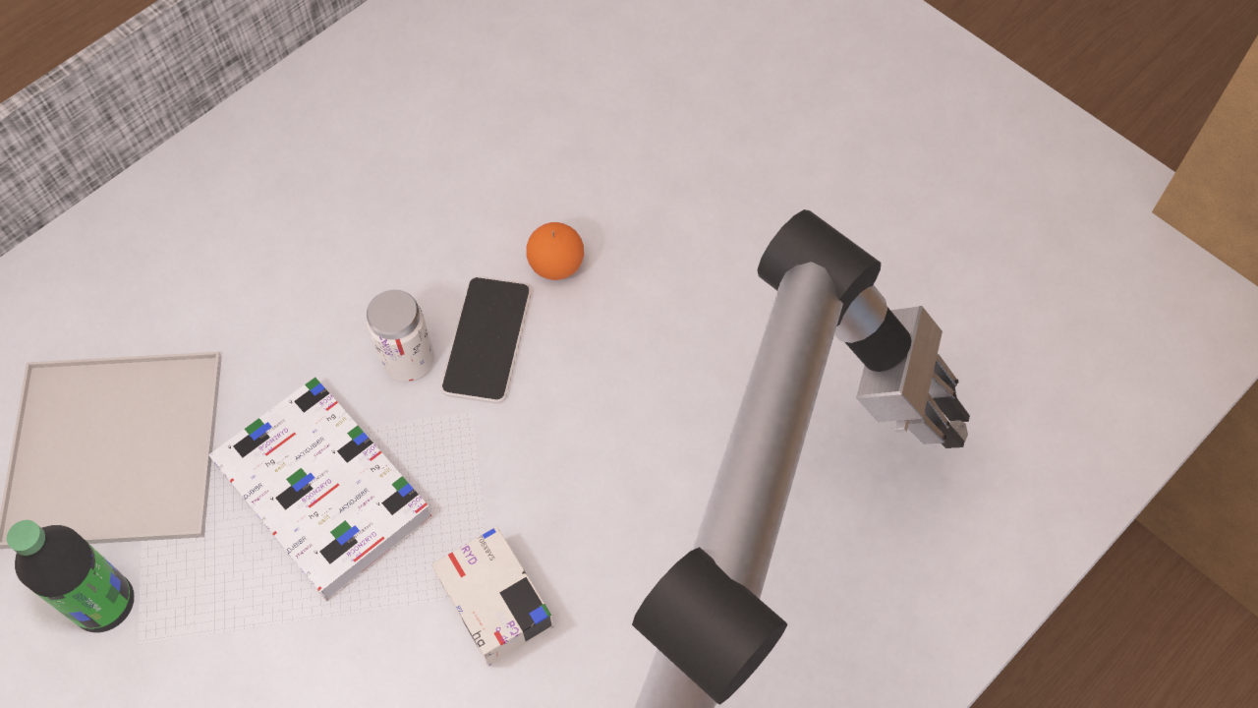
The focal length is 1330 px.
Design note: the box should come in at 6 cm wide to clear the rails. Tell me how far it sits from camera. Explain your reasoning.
Actual span ≈ 7.9 cm
Edge pixels: (459, 615), (527, 575)
Apparent span = √((527 − 459)² + (615 − 575)²) = 79 px
Distance from the camera = focal length × actual span ÷ apparent span = 1330 × 7.9 ÷ 79 = 133.0 cm
